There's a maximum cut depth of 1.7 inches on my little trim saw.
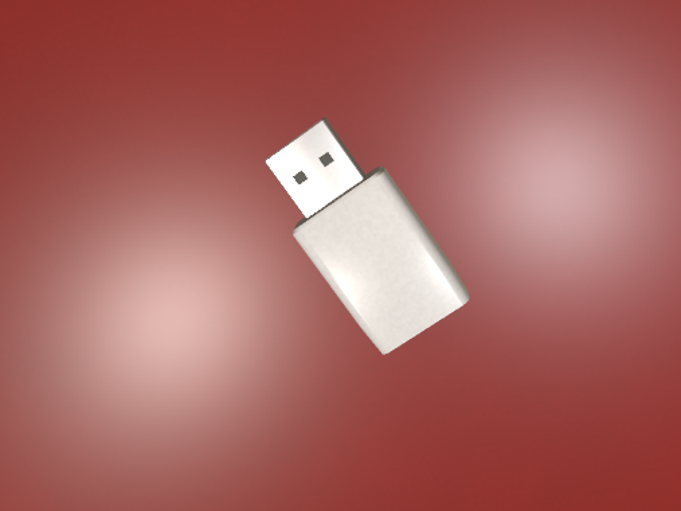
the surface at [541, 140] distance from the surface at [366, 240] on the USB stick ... 1.4 inches
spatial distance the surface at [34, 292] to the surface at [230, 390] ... 1.6 inches
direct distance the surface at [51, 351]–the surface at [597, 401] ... 4 inches
